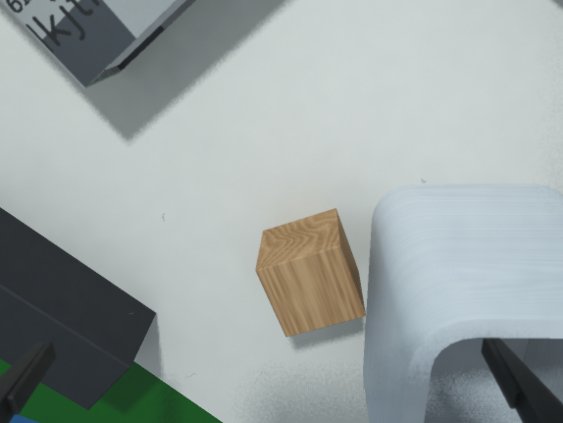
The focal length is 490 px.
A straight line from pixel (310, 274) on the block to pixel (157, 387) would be 120 mm long.
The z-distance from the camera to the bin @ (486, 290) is 125 mm.
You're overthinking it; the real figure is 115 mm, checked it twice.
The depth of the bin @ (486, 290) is 115 mm.
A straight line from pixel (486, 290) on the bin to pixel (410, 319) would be 19 mm long.
